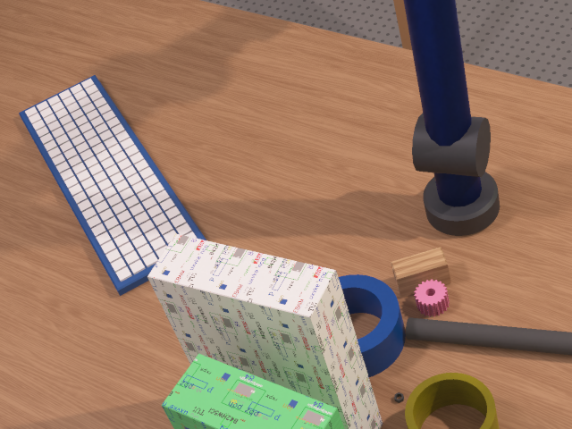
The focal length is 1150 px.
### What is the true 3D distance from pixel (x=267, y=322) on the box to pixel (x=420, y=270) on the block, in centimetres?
roughly 31.4 centimeters

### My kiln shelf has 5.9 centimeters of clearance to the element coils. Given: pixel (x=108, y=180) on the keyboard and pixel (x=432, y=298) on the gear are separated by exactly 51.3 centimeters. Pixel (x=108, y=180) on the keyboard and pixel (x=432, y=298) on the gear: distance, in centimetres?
51.3 centimeters

